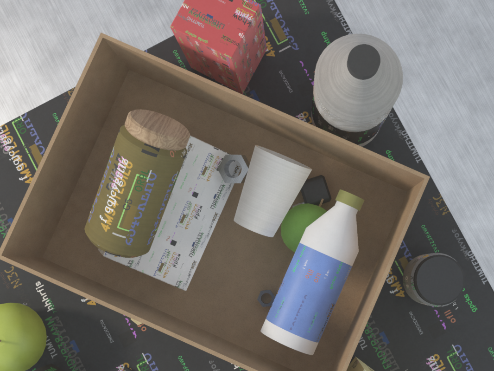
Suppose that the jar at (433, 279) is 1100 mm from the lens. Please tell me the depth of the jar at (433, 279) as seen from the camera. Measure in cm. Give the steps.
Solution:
Distance = 110.0 cm (your figure)
No estimate is needed, so the answer is 110.0 cm.
